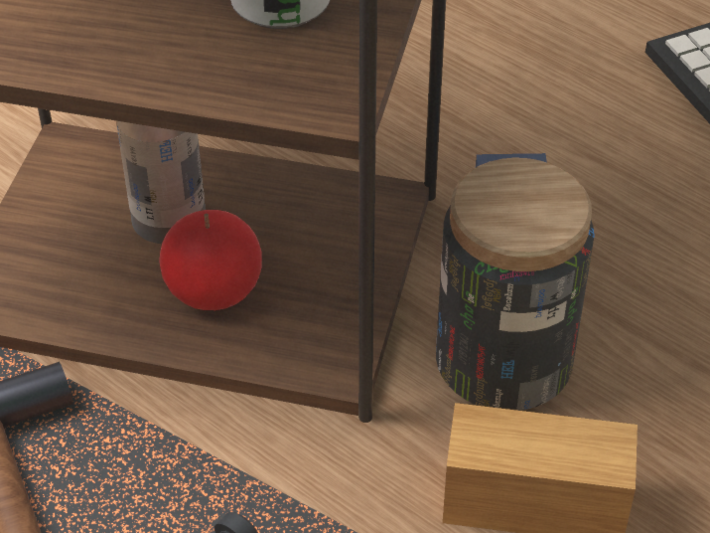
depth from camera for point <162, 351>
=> 919 millimeters
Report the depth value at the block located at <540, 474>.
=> 807 millimeters
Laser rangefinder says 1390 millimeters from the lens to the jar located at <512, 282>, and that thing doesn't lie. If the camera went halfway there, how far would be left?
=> 695 millimeters
